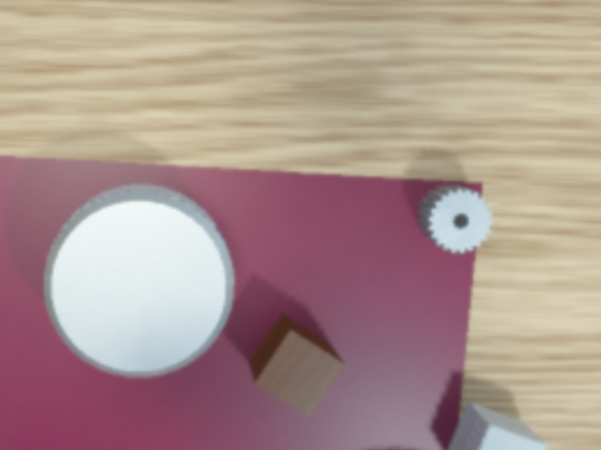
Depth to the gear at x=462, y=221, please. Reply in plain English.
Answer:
Approximately 42.3 centimeters.
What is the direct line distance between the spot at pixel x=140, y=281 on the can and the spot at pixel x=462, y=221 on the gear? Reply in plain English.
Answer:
It comes to 15.4 centimeters.
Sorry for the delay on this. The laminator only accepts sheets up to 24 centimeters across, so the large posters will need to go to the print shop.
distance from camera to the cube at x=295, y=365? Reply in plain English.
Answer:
Somewhere near 40.5 centimeters.
